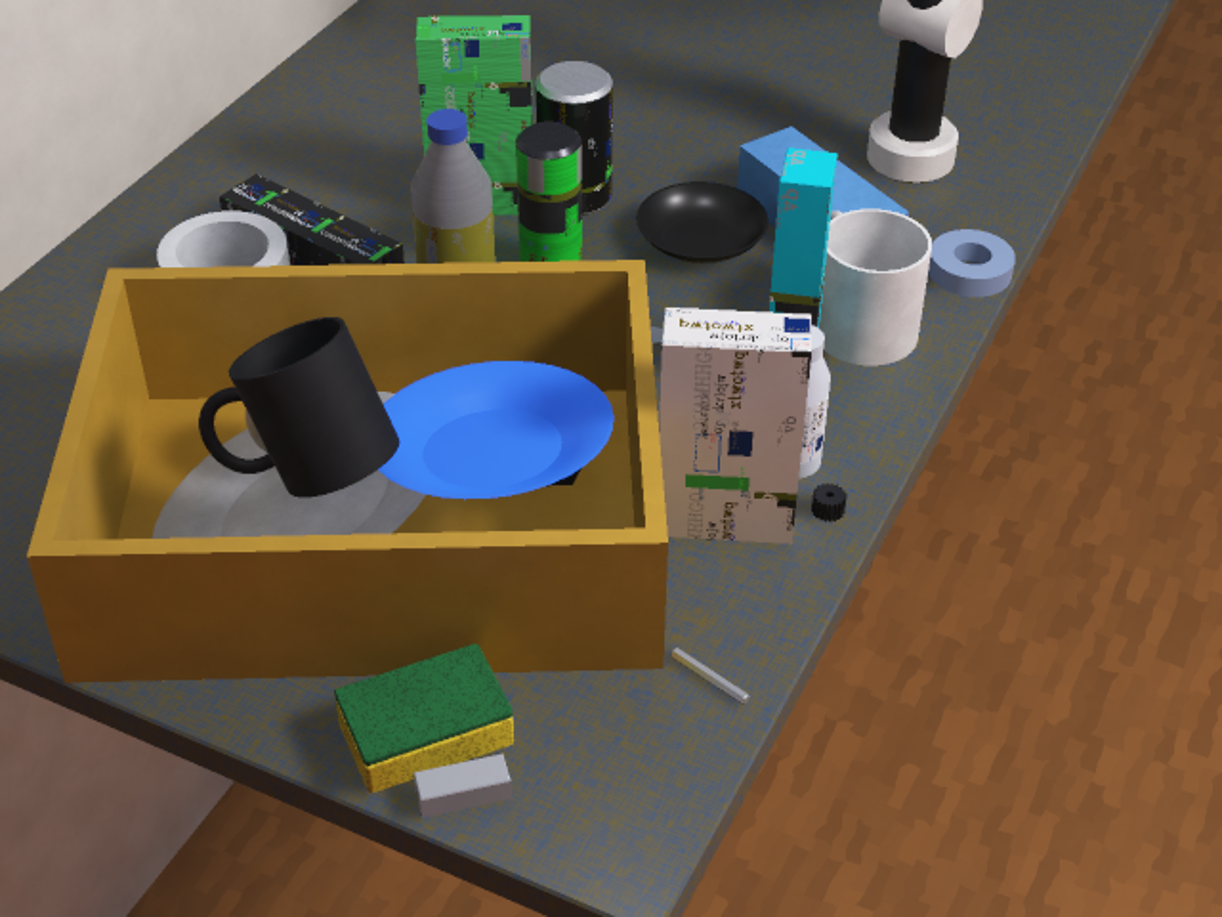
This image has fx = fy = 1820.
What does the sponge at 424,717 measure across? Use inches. 2.8
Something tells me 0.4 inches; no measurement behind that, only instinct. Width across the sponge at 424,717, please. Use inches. 2.8
